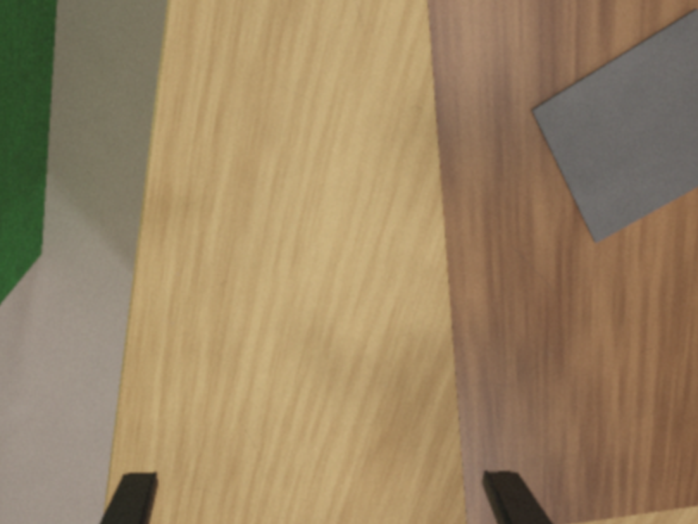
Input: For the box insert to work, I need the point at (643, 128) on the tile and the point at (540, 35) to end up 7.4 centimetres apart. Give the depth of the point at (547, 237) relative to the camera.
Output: Roughly 40 centimetres
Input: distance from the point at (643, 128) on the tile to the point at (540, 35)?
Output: Roughly 7.7 centimetres
